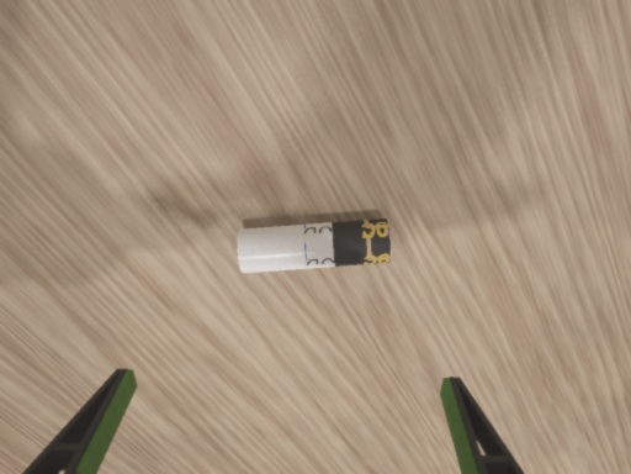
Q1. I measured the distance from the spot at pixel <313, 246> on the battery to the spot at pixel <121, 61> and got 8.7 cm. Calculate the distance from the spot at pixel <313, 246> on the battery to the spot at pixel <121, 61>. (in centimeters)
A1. 8.7 cm

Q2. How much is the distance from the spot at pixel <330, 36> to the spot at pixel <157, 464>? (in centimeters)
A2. 23.2 cm

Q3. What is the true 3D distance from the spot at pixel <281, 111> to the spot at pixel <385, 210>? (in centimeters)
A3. 5.3 cm

